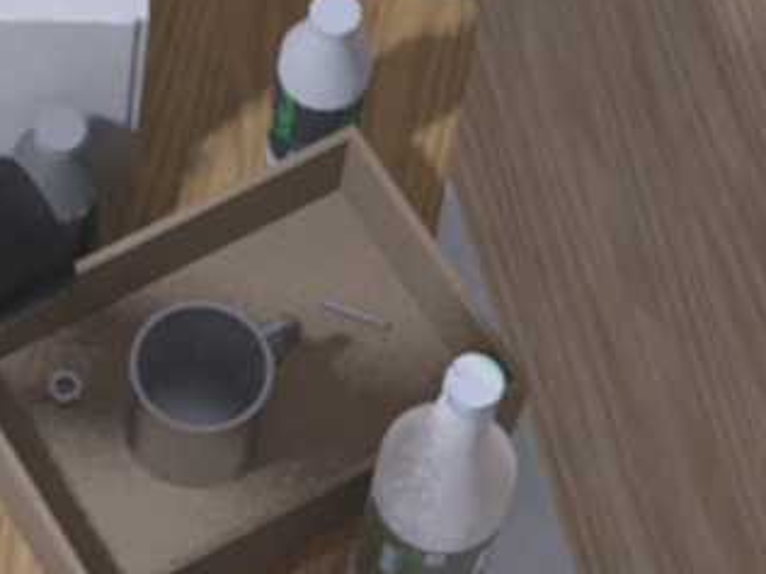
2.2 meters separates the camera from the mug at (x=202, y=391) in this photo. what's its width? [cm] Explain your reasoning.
Distance = 220.0 cm (as stated)
Opposite edges: (132, 361), (263, 412)
Apparent size = √((263 - 132)² + (412 - 361)²) = 141 px
Focal length ≈ 3590 px
True size = distance × apparent size / focal length = 220.0 × 141 / 3590 = 8.6 cm
